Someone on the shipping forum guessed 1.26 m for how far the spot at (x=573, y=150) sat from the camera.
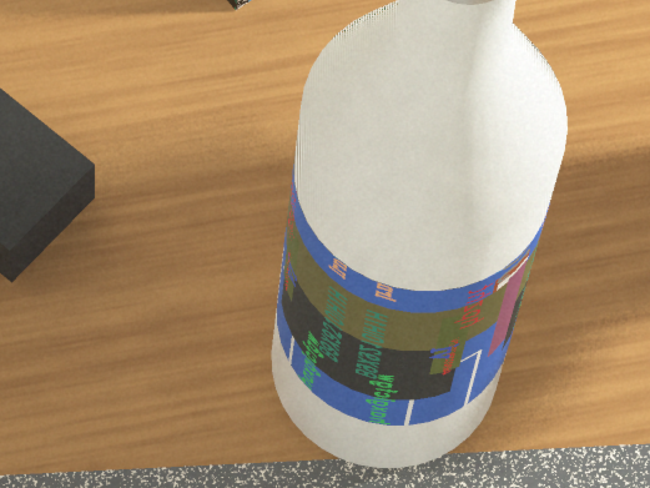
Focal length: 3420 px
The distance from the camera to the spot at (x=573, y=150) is 1.18 m.
